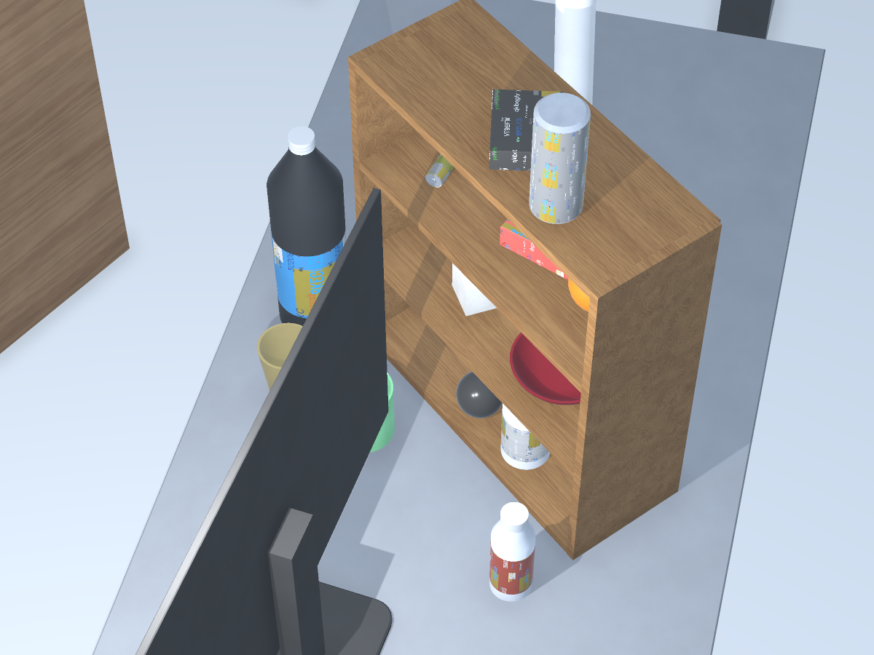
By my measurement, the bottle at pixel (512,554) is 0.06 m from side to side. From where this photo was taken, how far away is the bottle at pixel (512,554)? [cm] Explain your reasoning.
Real span = 6.0 cm (from the question)
Opposite edges: (490, 550), (533, 553)
Span in pixels = √((533 - 490)² + (553 - 550)²) = 43 px
Focal length ≈ 1990 px
Distance = focal length · real span / span in pixels = 1990 · 6.0 / 43 = 277.7 cm
